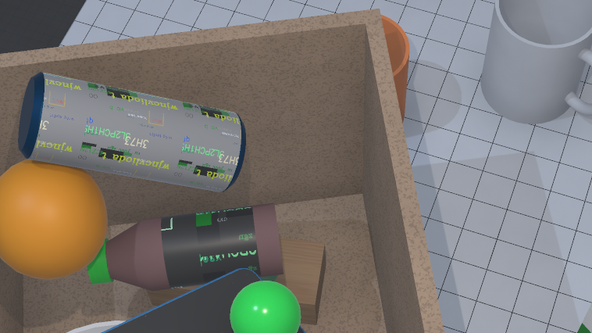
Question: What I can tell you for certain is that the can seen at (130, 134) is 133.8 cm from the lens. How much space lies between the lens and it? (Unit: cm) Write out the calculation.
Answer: Distance from the camera = 133.8 cm (your figure)
There's nothing to calculate: the depth is 133.8 cm.
